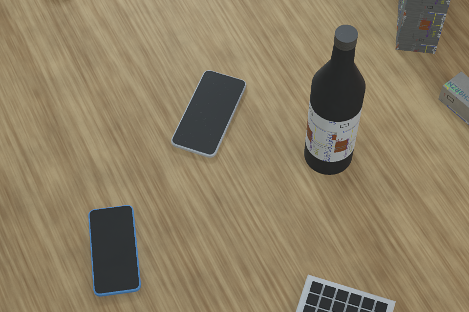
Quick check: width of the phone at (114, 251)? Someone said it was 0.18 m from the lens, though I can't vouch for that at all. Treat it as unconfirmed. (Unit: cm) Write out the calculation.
Distance ≈ 134.8 cm
Opposite edges: (90, 253), (137, 248)
Size in the image = √((137 - 90)² + (253 - 248)²) = 47 px
Focal length ≈ 910 px
Real size = distance × size in the image / focal length = 134.8 × 47 / 910 = 7.0 cm
